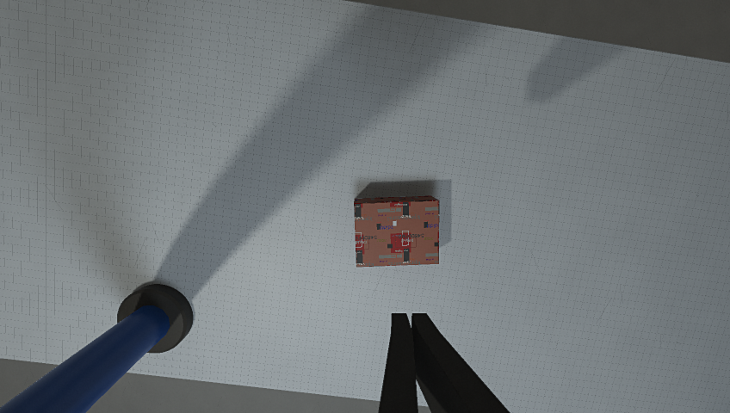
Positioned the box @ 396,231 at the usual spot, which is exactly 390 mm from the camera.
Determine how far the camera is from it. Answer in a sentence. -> The depth of the box @ 396,231 is 390 mm.
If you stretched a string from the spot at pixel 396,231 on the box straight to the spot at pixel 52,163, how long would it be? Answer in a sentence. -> A straight line from the spot at pixel 396,231 on the box to the spot at pixel 52,163 would be 443 mm long.
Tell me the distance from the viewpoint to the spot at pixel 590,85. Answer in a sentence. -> Along the camera's viewing axis, the spot at pixel 590,85 is 415 mm out.
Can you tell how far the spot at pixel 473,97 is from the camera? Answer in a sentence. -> The distance from the camera to the spot at pixel 473,97 is 414 mm.
